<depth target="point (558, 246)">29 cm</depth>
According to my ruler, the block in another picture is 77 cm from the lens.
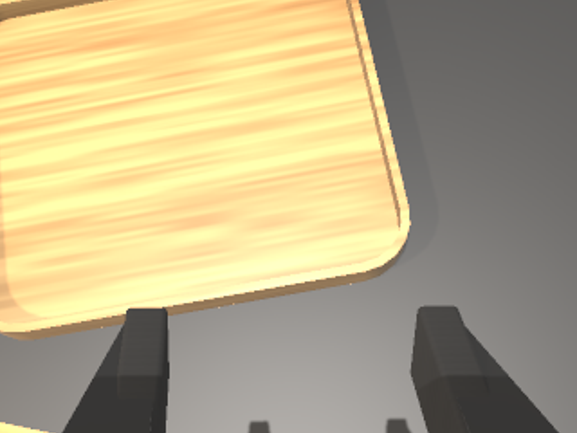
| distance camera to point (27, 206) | 30 cm |
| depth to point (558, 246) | 29 cm |
